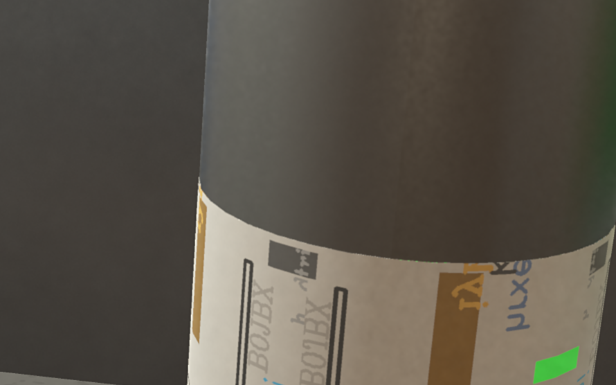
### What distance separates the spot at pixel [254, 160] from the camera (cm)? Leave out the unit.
26.9

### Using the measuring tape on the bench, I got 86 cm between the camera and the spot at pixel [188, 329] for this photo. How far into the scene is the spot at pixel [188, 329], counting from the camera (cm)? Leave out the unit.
86

